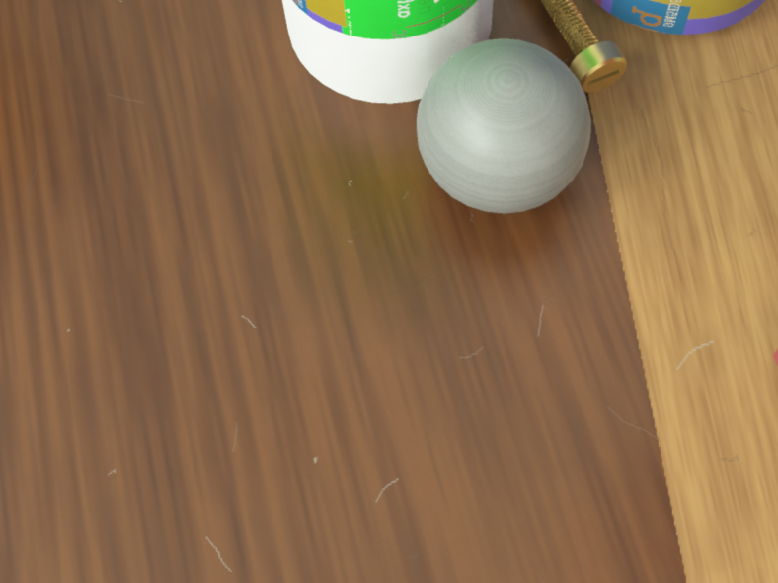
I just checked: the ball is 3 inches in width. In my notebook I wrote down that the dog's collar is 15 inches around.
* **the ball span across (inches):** 3
